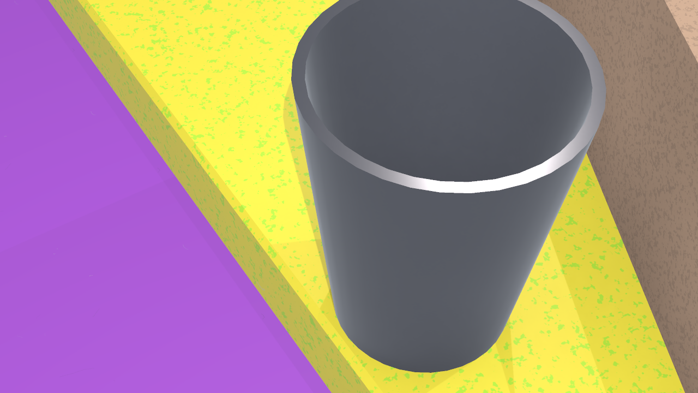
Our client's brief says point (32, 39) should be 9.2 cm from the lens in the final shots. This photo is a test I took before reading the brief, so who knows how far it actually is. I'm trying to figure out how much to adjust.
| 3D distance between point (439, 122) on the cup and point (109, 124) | 95.4 cm |
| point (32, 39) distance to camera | 129.4 cm |
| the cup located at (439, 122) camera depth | 29.8 cm |
